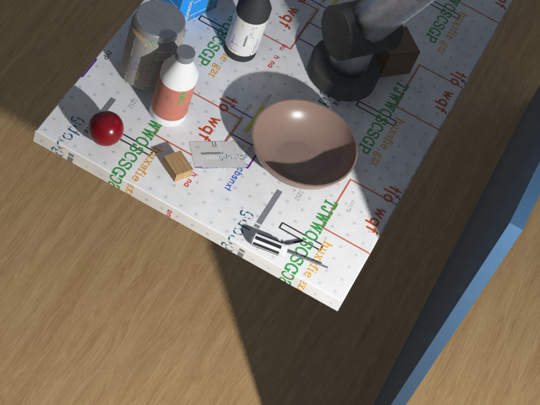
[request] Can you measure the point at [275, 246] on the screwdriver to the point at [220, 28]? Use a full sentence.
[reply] As the crow flies, the point at [275, 246] on the screwdriver to the point at [220, 28] is 0.5 metres.
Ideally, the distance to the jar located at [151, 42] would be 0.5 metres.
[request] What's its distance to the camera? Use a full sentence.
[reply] The z-distance from the camera to the jar located at [151, 42] is 2.4 metres.
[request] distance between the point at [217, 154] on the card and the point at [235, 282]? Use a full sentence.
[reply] The direct distance between the point at [217, 154] on the card and the point at [235, 282] works out to 0.8 metres.
